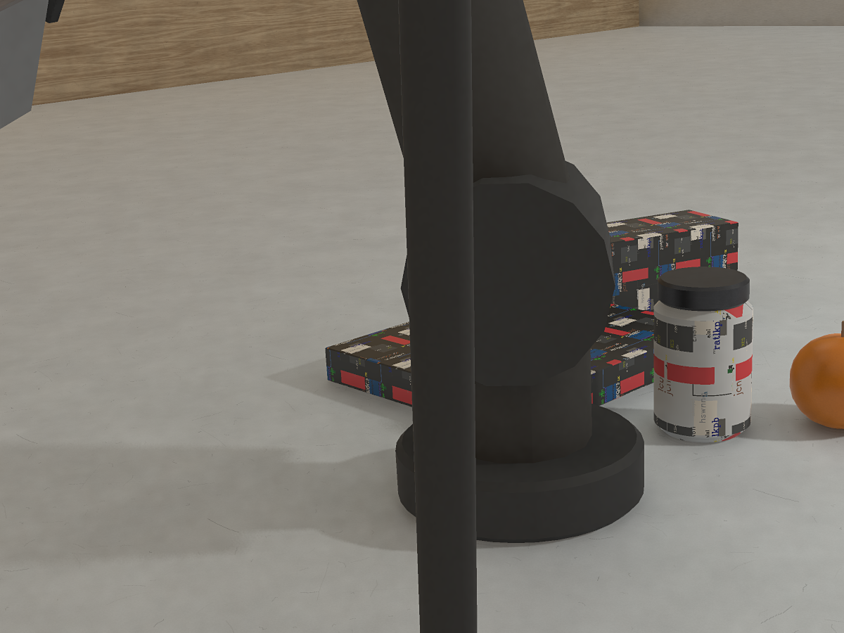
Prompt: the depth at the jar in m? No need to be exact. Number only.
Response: 0.77

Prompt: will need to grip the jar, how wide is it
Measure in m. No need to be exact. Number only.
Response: 0.06

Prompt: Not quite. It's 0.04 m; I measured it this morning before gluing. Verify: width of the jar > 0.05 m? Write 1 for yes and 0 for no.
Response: 0

